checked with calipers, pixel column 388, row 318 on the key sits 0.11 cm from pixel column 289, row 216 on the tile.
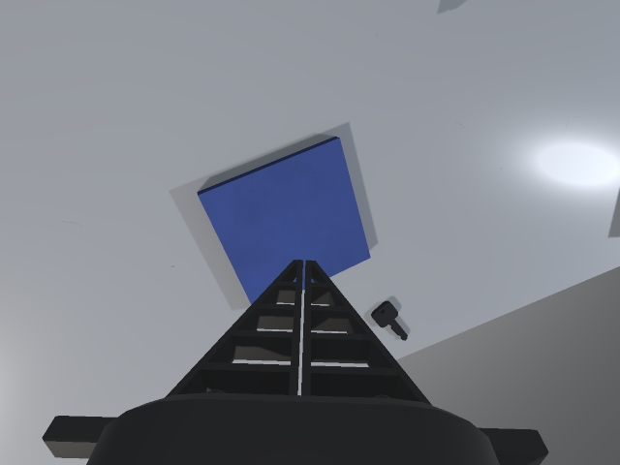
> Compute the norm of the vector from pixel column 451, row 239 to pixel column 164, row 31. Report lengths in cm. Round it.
About 24 cm.
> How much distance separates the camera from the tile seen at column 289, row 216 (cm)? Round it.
Looks like 22 cm.
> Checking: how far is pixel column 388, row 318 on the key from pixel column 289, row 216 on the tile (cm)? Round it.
About 13 cm, going by the photo. Is 0.11 cm a typo?
